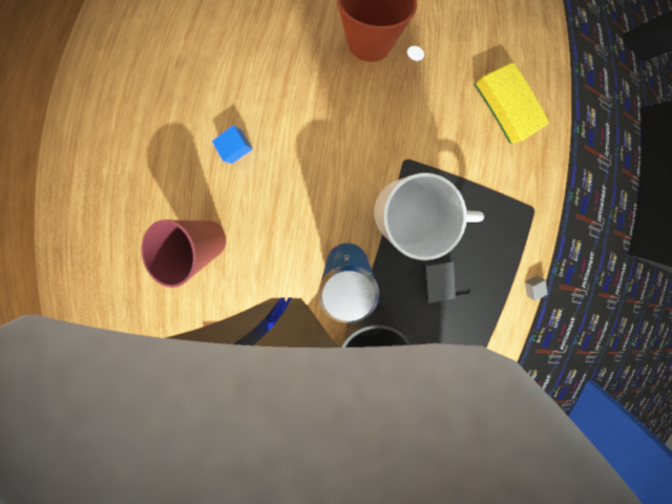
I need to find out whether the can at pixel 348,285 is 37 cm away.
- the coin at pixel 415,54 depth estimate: 32 cm.
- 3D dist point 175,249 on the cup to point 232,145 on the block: 15 cm.
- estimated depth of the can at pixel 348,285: 25 cm.
